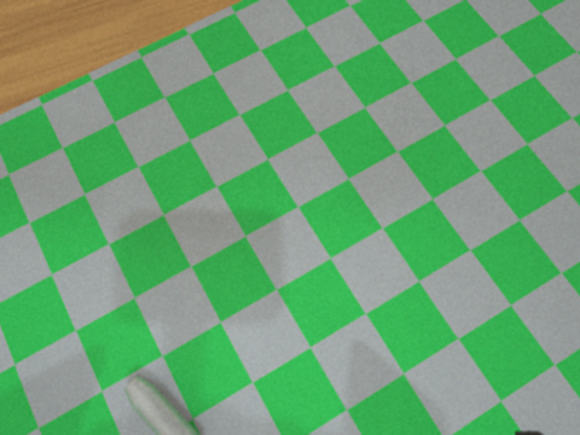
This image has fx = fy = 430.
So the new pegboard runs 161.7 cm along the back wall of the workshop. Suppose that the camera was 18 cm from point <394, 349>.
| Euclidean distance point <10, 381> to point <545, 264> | 23 cm |
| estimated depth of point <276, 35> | 22.3 cm |
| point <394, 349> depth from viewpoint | 18 cm |
